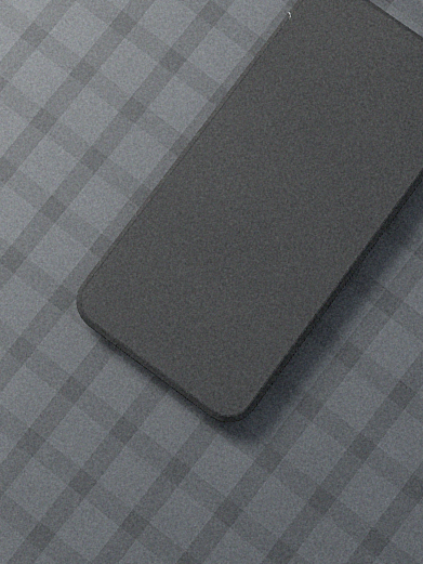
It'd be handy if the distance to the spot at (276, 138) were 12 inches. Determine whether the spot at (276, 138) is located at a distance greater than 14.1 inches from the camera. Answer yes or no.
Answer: yes
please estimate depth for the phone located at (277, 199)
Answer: about 21.5 inches
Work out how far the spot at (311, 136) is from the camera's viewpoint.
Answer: about 21.6 inches
